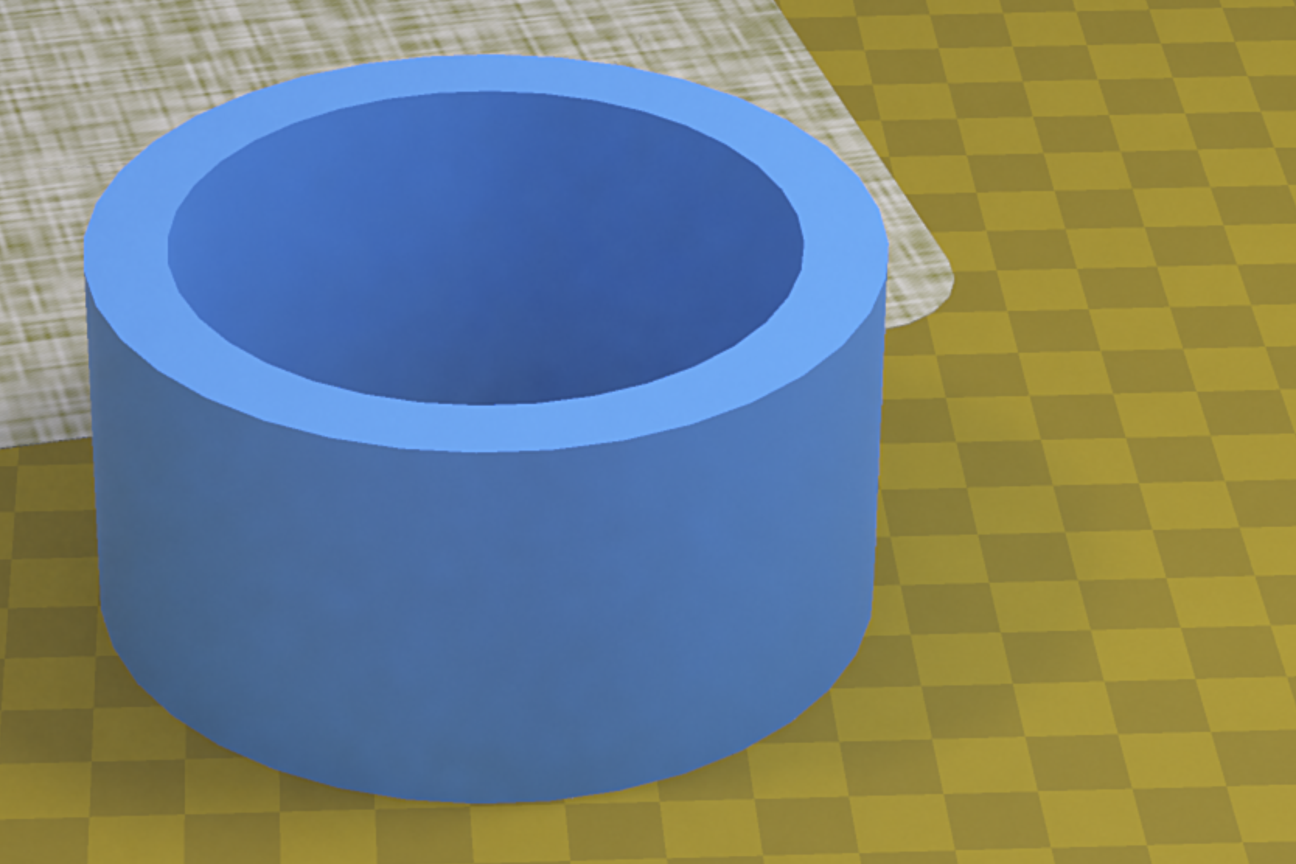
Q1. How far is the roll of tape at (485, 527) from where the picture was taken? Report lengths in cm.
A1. 56.7 centimetres

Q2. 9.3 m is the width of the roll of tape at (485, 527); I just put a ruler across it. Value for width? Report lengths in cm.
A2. I think there's been a mix-up: it looks like 9.3 centimetres, not 9.3 m.

